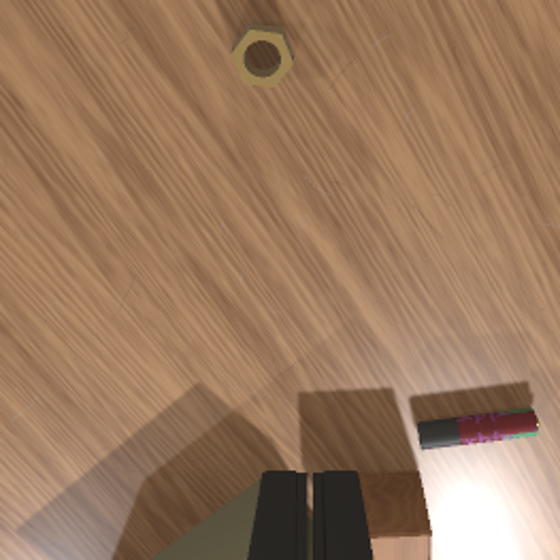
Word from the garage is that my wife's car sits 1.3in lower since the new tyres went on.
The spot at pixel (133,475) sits 13.1in from the camera.
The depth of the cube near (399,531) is 12in.
